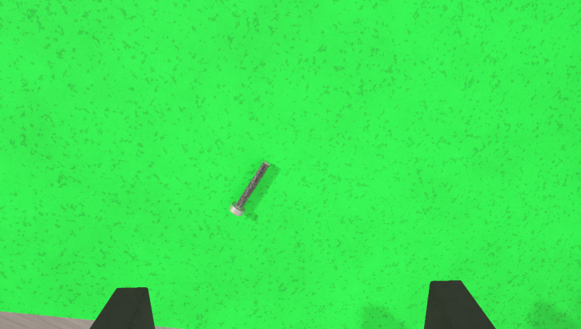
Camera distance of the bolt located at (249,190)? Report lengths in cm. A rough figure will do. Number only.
20

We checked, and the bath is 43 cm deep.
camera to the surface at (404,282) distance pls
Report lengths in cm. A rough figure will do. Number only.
24

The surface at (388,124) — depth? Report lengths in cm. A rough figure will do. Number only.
20

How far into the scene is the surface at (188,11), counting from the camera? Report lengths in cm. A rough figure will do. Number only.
17

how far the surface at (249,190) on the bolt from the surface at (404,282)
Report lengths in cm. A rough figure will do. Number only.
11

